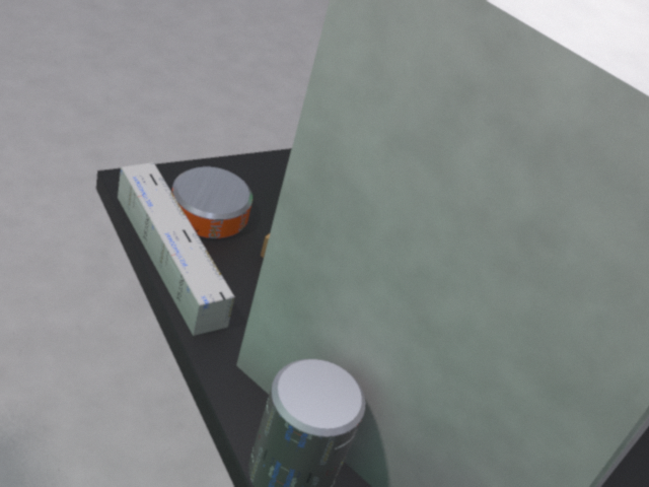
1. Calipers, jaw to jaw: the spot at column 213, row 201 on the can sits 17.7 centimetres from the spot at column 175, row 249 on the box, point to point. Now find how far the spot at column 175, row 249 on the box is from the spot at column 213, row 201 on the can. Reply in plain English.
Straight-line distance, the spot at column 213, row 201 on the can to the spot at column 175, row 249 on the box: 17.7 centimetres.
